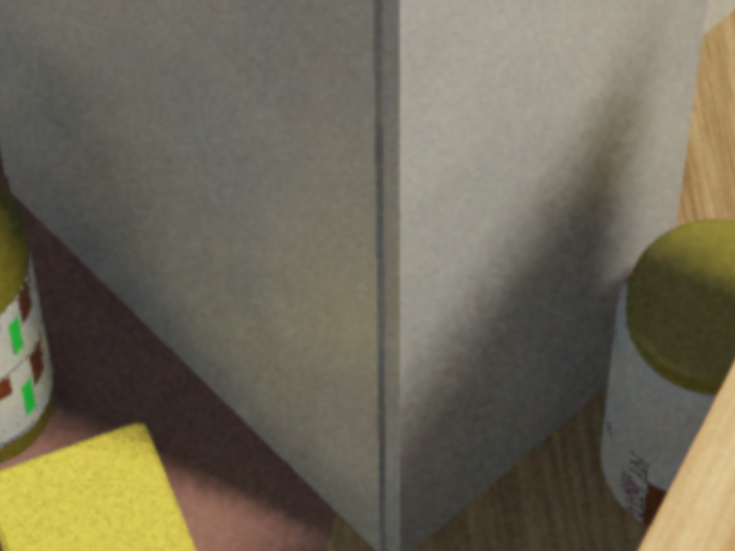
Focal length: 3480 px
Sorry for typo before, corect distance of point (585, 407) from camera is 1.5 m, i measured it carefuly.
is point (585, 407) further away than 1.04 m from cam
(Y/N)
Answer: Y
